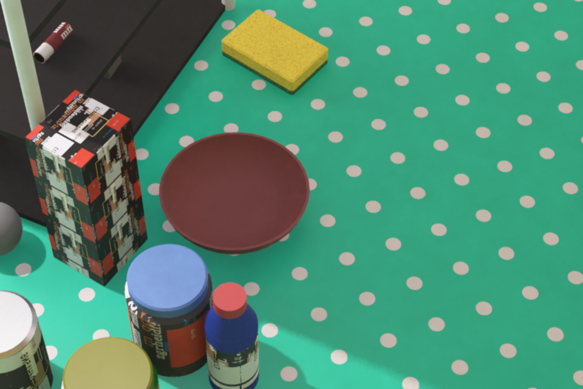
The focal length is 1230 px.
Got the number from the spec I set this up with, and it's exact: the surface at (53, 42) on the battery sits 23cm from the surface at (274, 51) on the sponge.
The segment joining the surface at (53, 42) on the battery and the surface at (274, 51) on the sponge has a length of 23cm.
